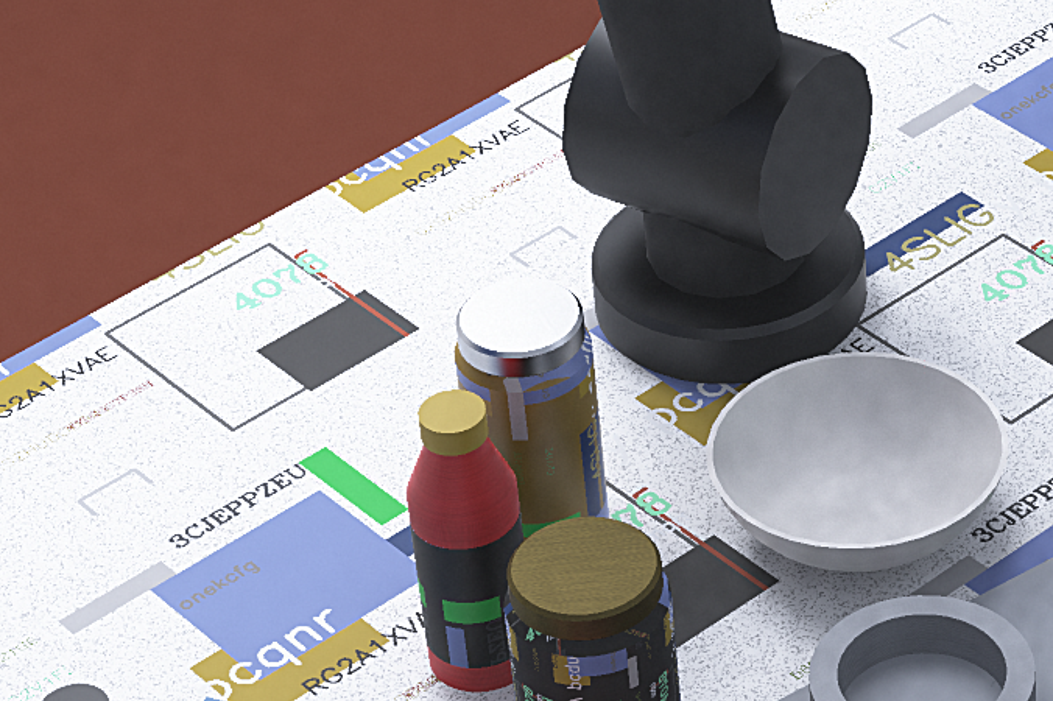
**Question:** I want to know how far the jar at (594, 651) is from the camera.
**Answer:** Somewhere near 175 centimeters.

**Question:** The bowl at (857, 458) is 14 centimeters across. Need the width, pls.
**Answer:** 14 centimeters, going by the figure you gave.

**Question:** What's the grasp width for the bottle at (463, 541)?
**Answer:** 5 centimeters

